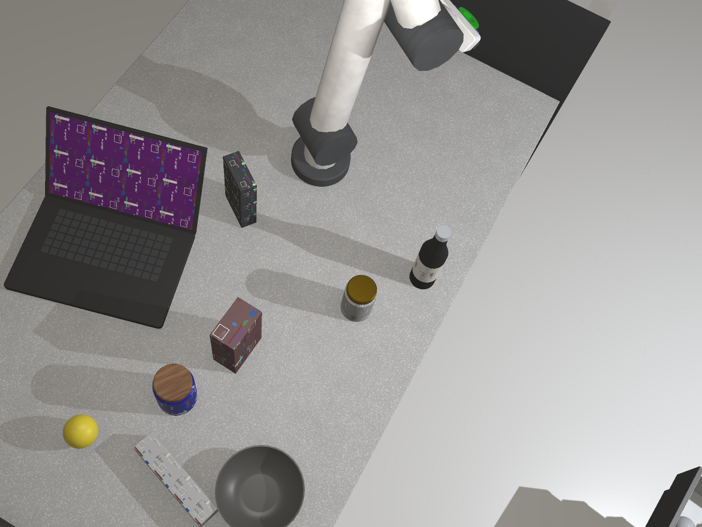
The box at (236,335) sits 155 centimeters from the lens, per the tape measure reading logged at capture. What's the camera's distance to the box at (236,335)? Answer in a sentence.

No need to estimate: it's 155 centimeters.

